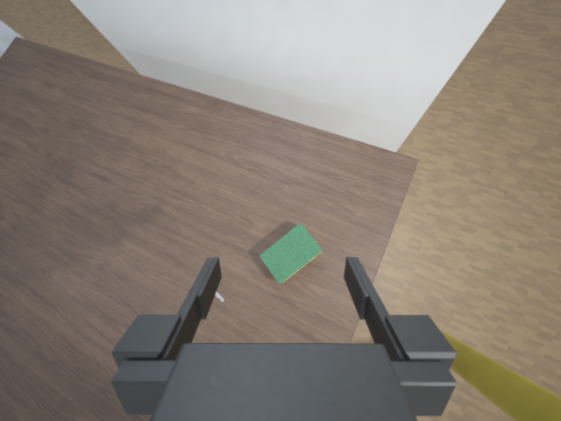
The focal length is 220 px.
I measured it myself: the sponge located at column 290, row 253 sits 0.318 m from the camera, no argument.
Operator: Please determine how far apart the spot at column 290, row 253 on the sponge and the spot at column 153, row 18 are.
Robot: 0.736 m.
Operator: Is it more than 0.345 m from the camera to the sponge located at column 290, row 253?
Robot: No.
